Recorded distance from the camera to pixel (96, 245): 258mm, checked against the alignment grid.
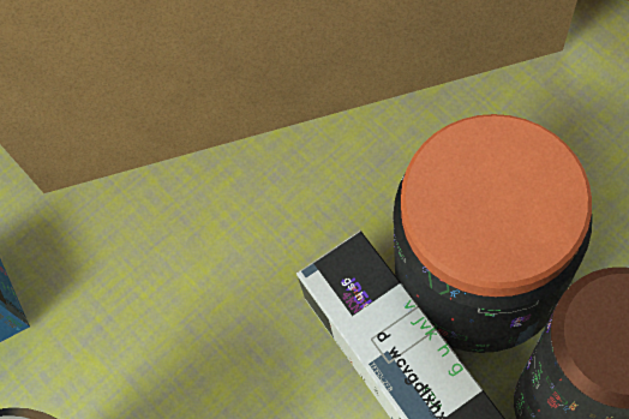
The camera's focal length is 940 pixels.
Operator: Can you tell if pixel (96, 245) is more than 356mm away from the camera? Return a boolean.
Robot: false
